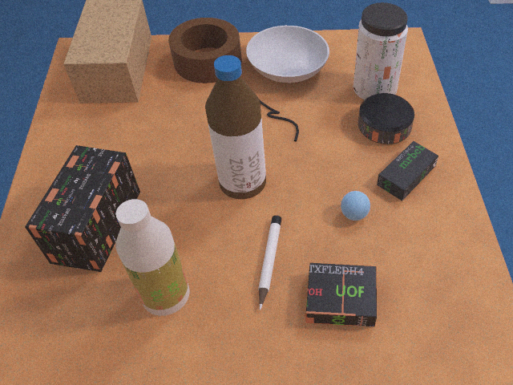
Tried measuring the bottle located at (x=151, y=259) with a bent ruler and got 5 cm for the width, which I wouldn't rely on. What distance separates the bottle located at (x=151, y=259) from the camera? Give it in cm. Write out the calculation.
True span ≈ 5.4 cm
Endpoints: (124, 267), (174, 246)
Span in pixels = √((174 − 124)² + (267 − 246)²) = 54 px
Focal length ≈ 550 px
Depth = focal length × true span / span in pixels = 550 × 5.4 / 54 = 55.0 cm
